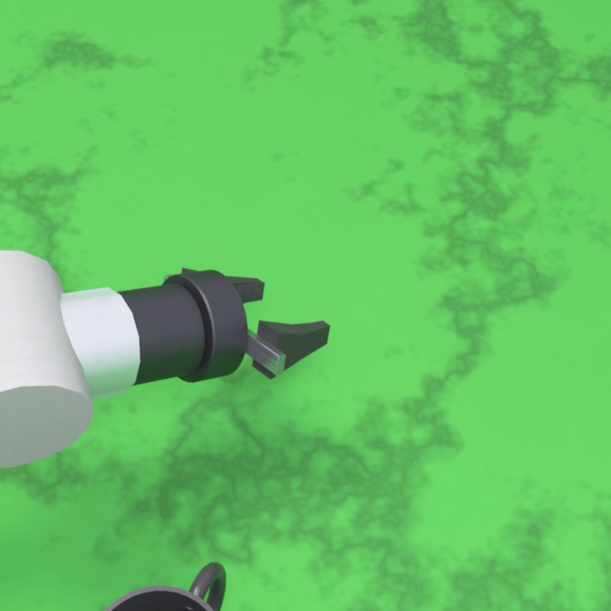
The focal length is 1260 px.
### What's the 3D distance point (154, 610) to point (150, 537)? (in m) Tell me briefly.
~0.11 m

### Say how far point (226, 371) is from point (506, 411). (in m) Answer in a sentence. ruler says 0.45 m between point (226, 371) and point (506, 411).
It's 0.45 m.

